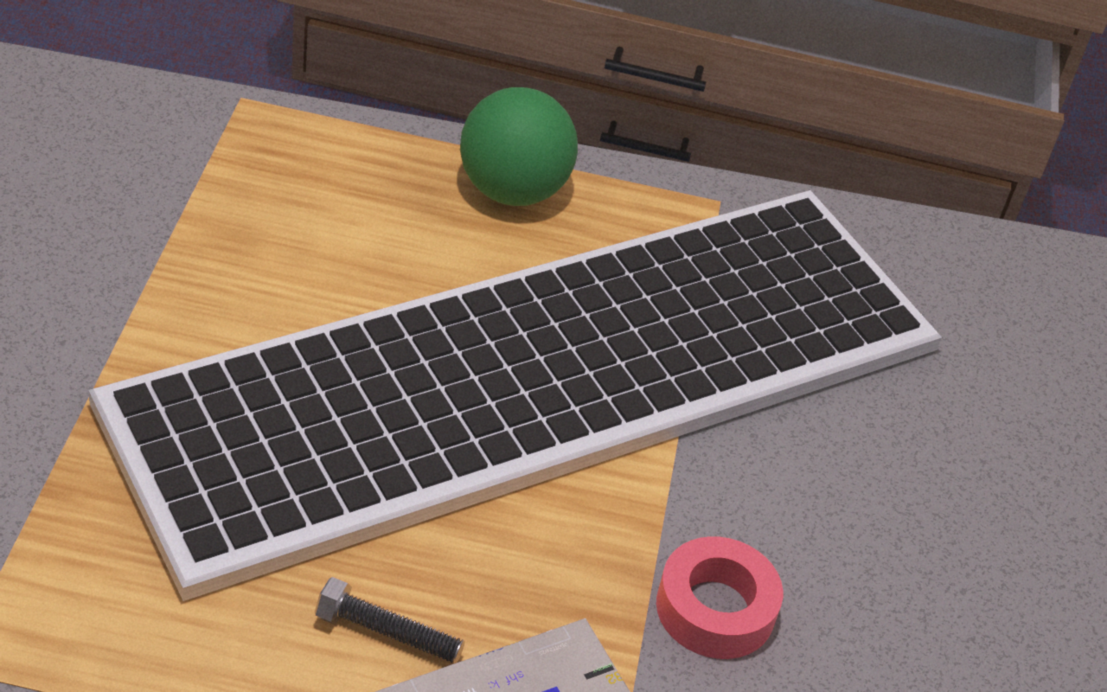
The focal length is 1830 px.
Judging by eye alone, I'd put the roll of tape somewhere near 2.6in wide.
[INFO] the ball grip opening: 2.6in
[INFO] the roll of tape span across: 2.2in
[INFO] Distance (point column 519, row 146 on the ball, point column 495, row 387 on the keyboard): 6in
